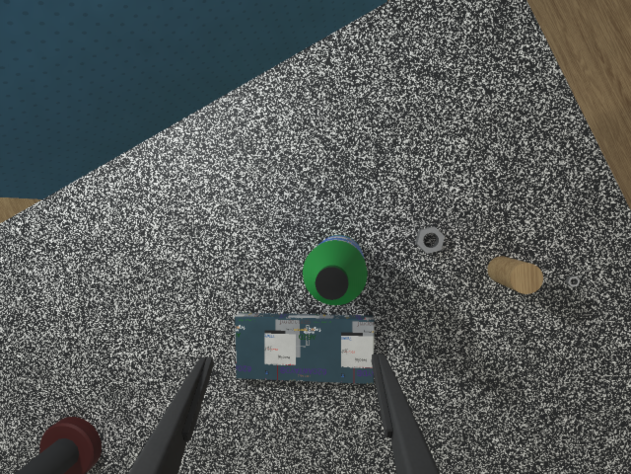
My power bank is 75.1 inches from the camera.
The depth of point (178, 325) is 21.1 inches.
